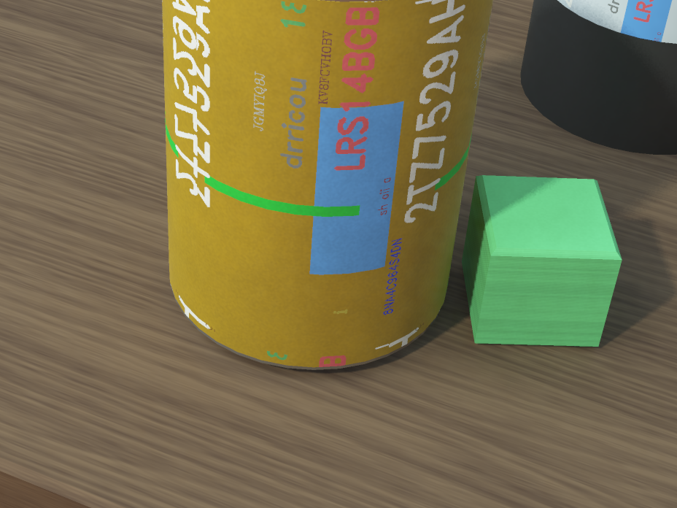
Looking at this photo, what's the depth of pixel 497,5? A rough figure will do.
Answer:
46 centimetres
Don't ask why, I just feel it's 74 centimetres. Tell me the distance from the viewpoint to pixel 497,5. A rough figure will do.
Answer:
46 centimetres
